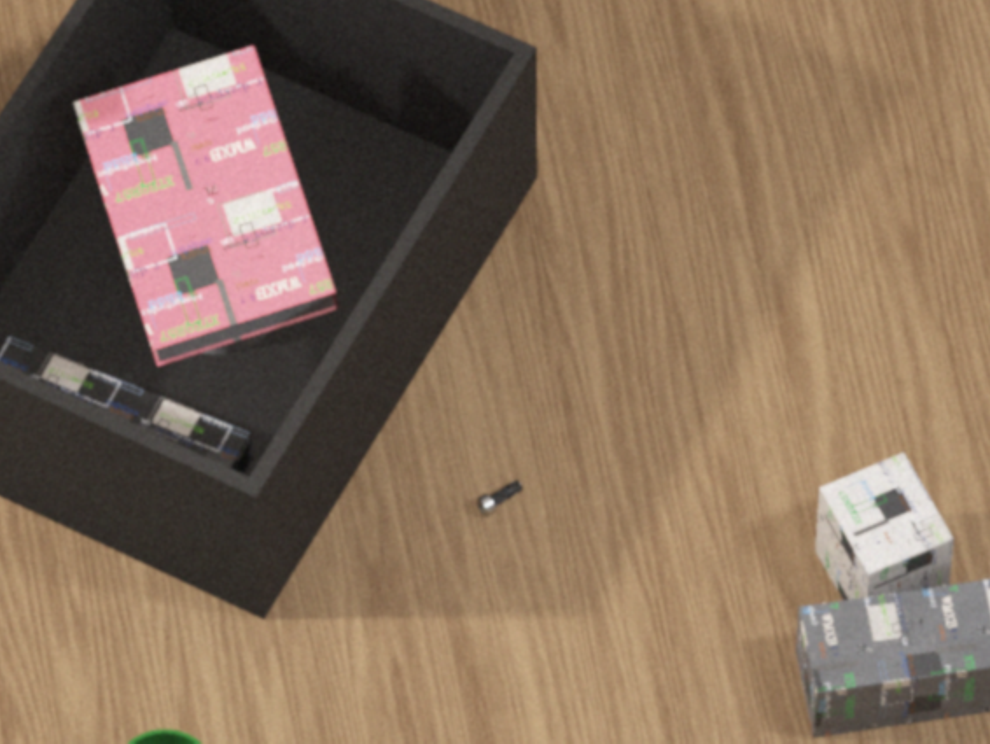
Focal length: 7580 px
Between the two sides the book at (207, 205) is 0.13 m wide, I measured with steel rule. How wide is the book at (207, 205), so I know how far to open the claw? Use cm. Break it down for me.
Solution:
Actual size ~ 13.0 cm (from the question)
Answer: 13.0 cm
